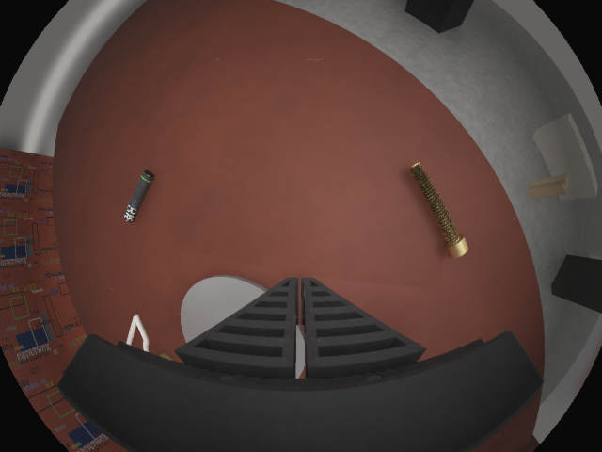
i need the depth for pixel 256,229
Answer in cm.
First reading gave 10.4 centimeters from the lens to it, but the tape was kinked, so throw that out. 10.7 centimeters
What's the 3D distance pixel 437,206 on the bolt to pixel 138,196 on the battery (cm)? 19.2 centimeters
